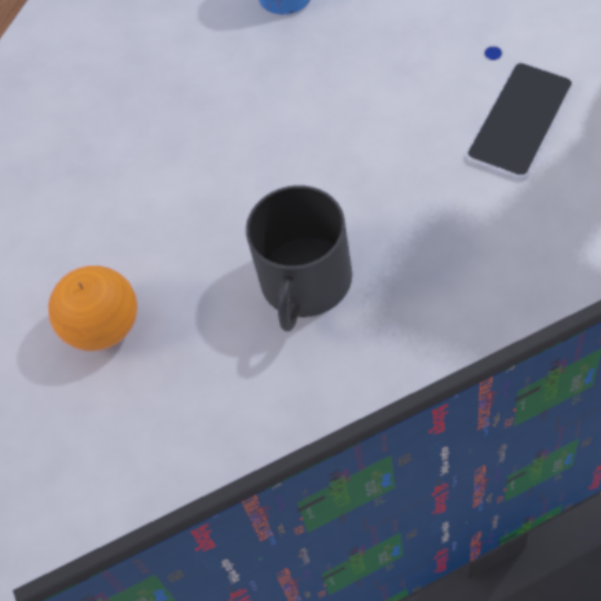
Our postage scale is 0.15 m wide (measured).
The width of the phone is 0.07 m.
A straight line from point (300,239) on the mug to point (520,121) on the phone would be 0.27 m long.
